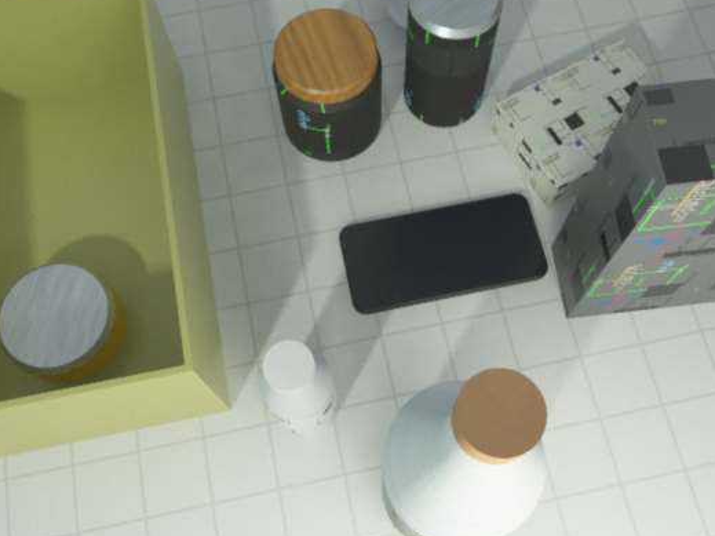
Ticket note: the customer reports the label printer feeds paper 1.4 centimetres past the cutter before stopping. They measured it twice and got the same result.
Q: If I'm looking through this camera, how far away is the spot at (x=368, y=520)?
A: About 52.2 centimetres.
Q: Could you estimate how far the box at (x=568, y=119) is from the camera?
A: About 59.3 centimetres.
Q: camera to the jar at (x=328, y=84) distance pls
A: About 53.9 centimetres.
